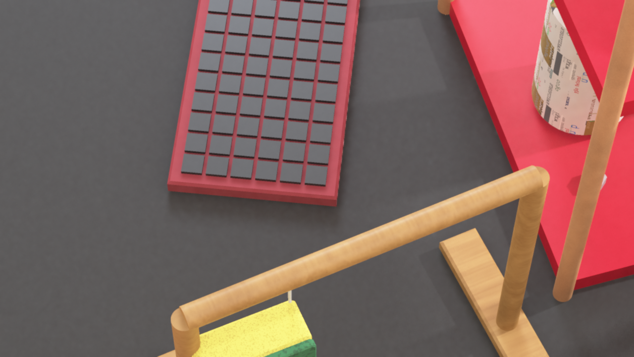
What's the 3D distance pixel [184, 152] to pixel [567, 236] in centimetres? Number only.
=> 31
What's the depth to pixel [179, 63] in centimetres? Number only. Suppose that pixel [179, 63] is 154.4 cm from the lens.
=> 154.4
